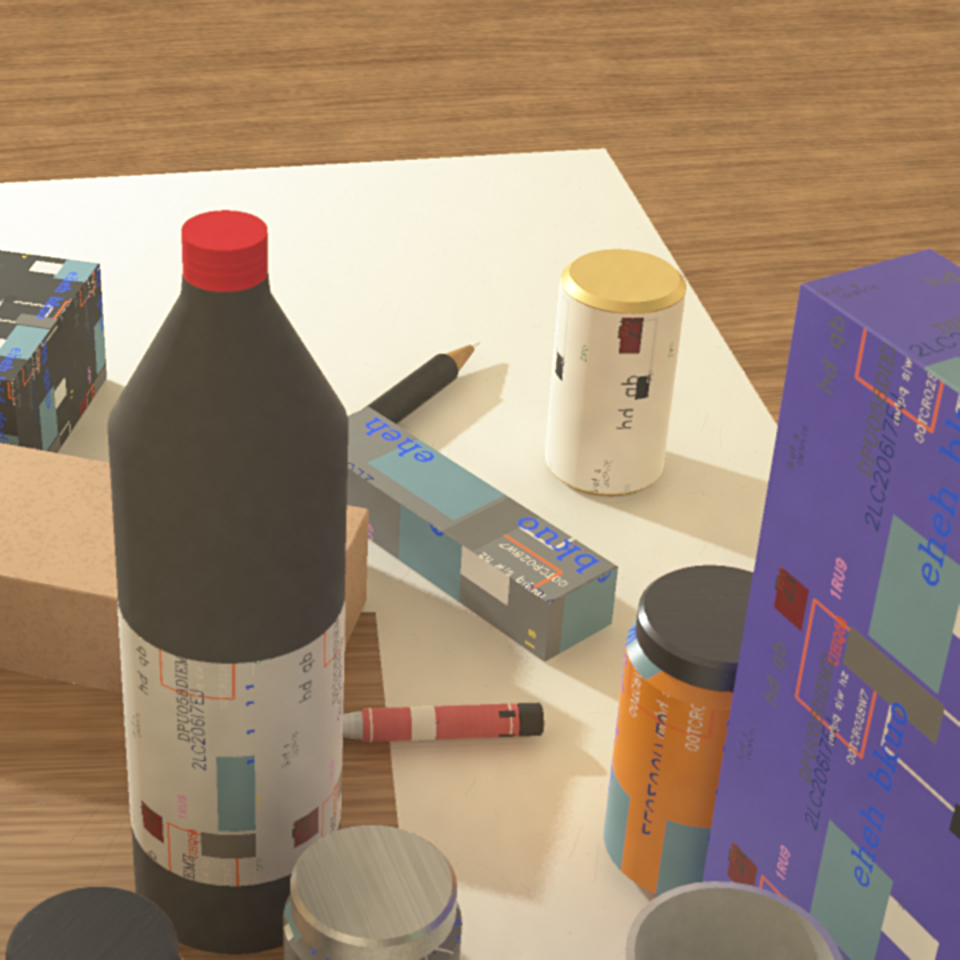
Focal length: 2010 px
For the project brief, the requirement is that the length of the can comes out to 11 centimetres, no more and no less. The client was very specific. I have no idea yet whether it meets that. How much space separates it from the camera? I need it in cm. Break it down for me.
True span ≈ 13.3 cm
Edge pixels: (599, 495), (627, 250)
Span in the image = √((627 − 599)² + (495 − 250)²) = 247 px
Distance from the camera = focal length × true span / span in the image = 2010 × 13.3 / 247 = 108.2 cm
